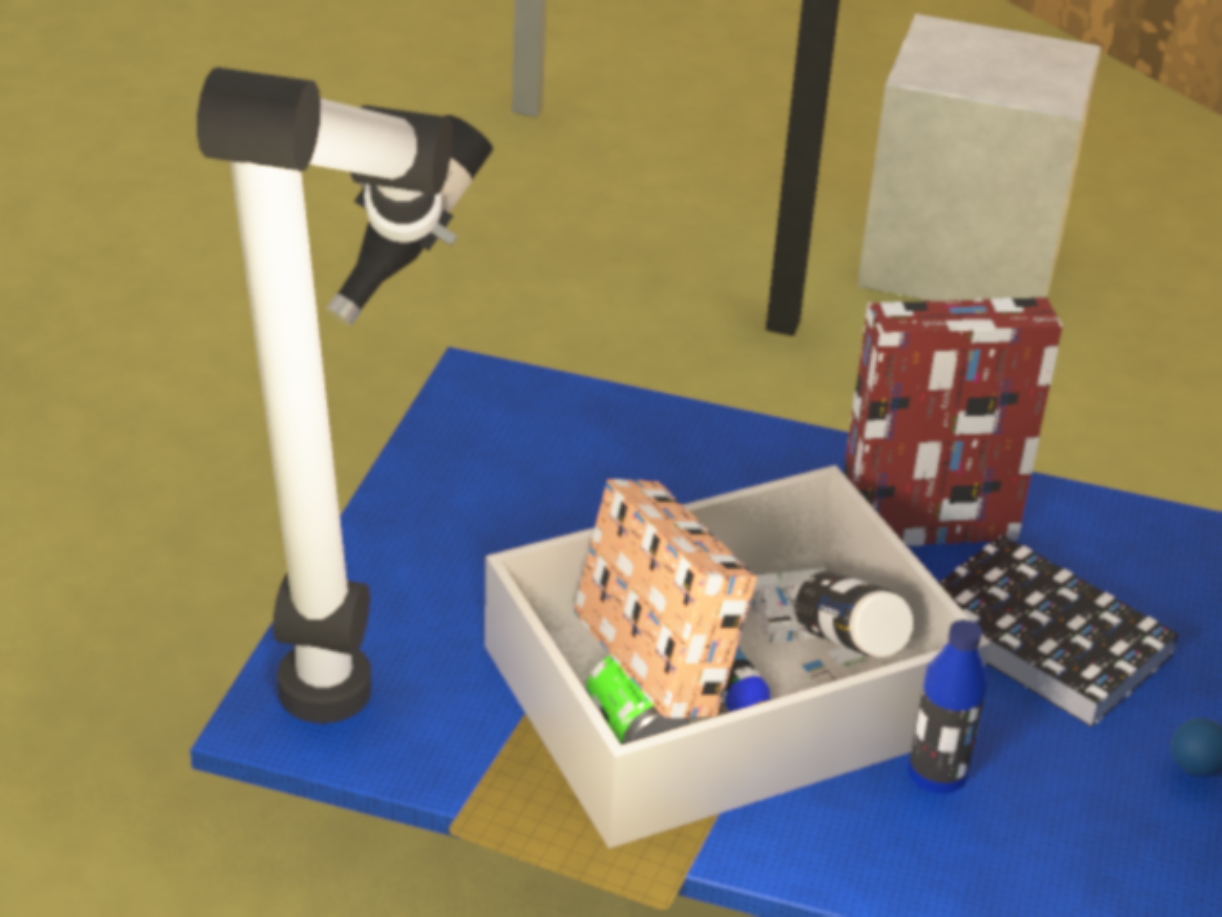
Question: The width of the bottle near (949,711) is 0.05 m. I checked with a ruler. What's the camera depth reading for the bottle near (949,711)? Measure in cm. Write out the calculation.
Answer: Real span ~ 5.0 cm (as stated)
Endpoints: (921, 700), (980, 712)
Span in the image = sqrt((980 - 921)**2 + (712 - 700)**2) = 60 px
Focal length ~ 2190 px
Depth = focal length * real span / span in the image = 2190 * 5.0 / 60 = 182.5 cm
